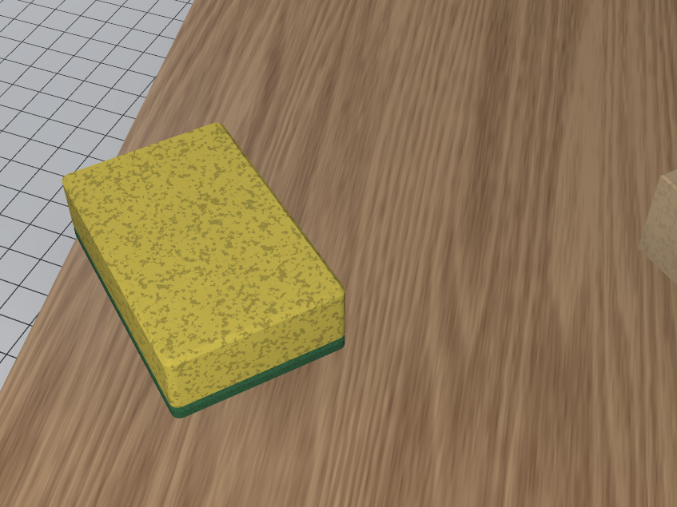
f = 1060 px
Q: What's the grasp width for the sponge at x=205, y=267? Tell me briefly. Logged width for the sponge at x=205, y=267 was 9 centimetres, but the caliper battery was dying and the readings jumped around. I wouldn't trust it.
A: The true width of the sponge at x=205, y=267 is 7.8 centimetres.
